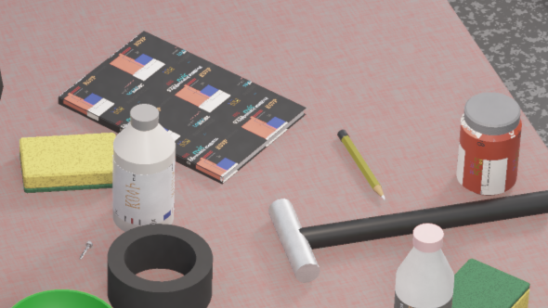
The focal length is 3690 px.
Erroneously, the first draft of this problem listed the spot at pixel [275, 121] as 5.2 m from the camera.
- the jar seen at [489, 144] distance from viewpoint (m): 4
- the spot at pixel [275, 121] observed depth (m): 4.1
